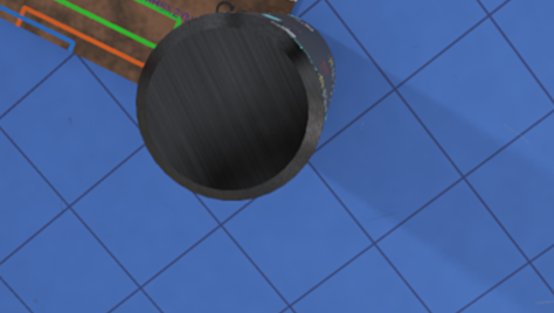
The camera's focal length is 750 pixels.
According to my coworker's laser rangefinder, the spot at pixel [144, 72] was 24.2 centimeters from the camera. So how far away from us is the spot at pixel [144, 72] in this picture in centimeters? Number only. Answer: 24.2
